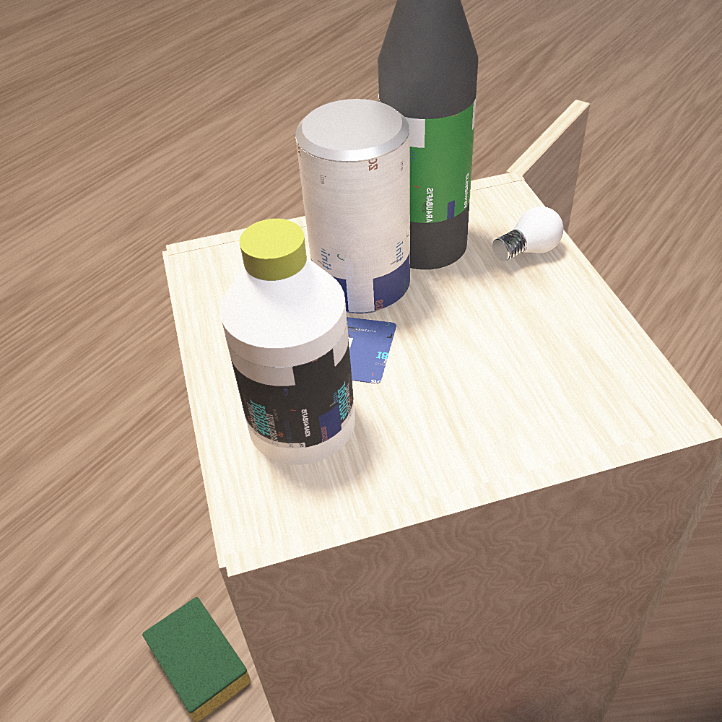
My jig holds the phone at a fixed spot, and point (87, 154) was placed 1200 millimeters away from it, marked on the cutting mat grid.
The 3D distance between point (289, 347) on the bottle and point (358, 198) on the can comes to 89 millimeters.
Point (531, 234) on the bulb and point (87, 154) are 993 millimeters apart.
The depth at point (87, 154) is 1200 millimeters.
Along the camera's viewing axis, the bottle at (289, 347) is 268 millimeters out.
